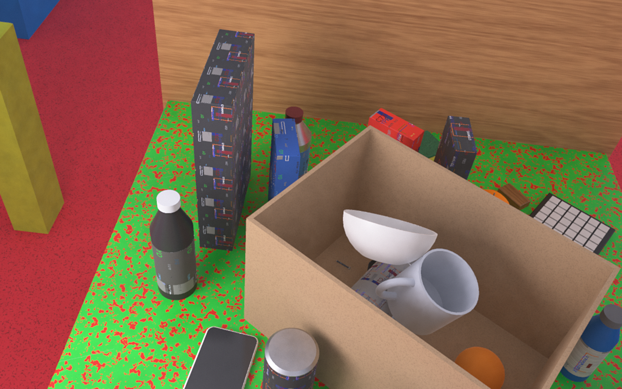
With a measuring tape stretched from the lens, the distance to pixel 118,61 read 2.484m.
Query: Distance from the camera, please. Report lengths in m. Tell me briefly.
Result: That's 2.484m.
